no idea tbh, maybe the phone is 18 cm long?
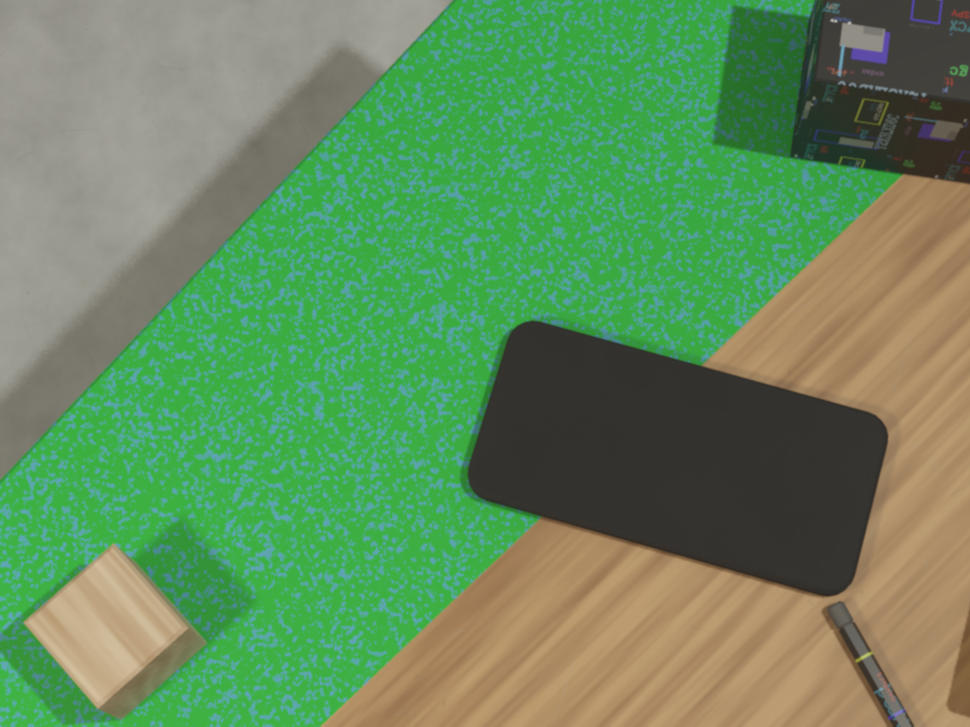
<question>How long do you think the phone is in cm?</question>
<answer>15.3cm</answer>
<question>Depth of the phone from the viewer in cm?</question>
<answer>74.8cm</answer>
